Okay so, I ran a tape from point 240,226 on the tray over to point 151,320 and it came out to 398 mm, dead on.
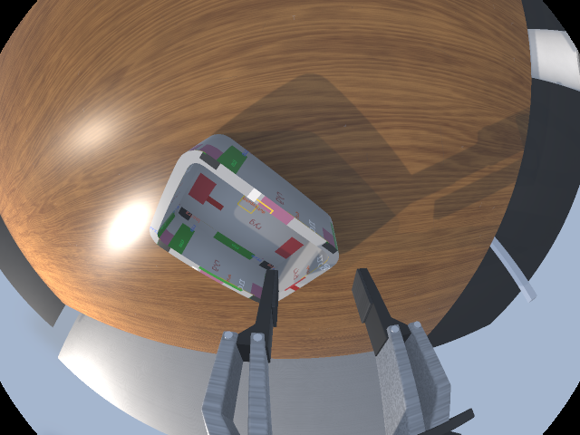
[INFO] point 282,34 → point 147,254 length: 281 mm
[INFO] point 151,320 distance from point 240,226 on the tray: 398 mm
